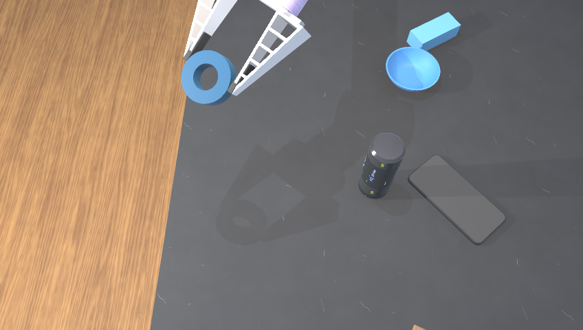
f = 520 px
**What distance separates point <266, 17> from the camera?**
Around 106.5 cm.

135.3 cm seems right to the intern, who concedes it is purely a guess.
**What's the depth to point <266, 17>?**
Around 106.5 cm.

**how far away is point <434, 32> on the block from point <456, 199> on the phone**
Around 34.5 cm.

